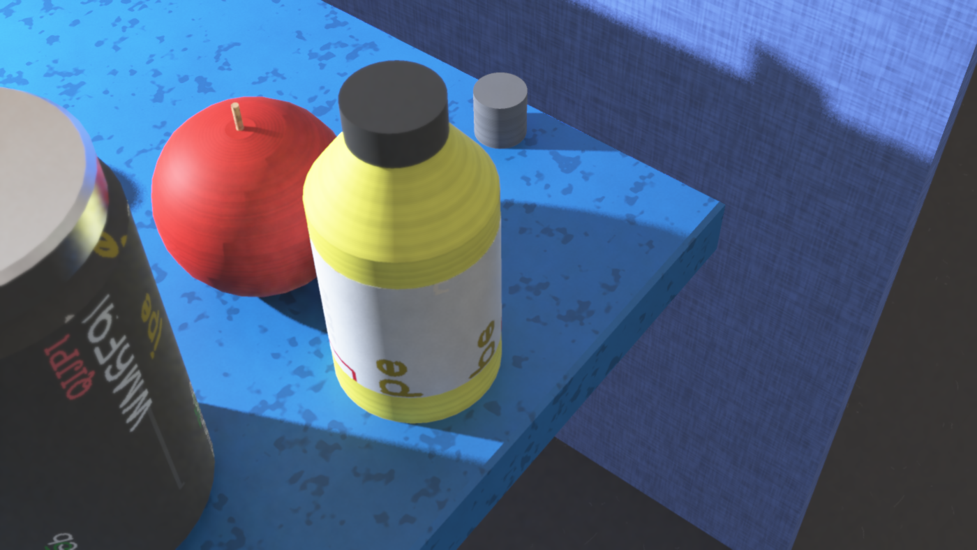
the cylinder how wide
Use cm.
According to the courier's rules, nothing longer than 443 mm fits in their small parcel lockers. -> 2.1
